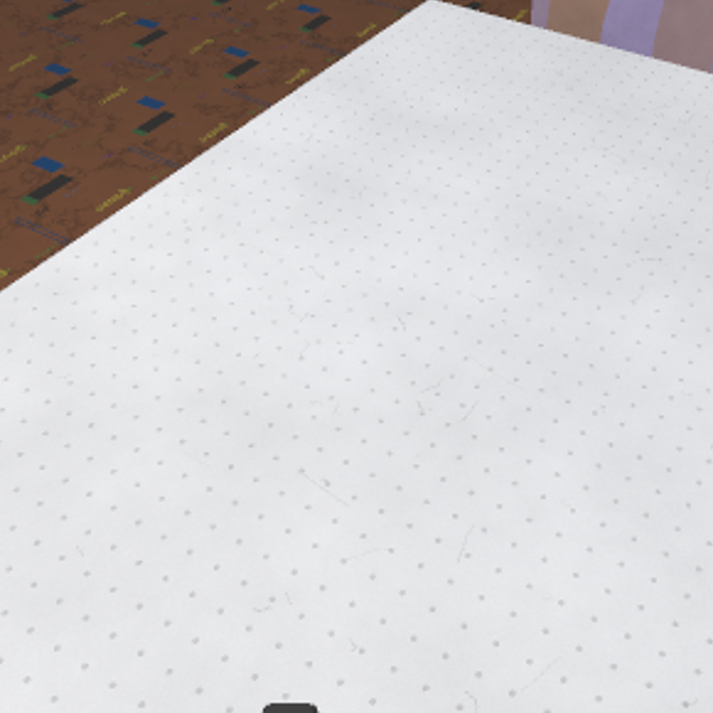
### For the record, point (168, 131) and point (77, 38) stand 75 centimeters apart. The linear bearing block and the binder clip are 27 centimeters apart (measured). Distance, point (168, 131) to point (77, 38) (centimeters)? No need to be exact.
75 centimeters

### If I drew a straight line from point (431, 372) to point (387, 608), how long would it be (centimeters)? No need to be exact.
Approximately 12 centimeters

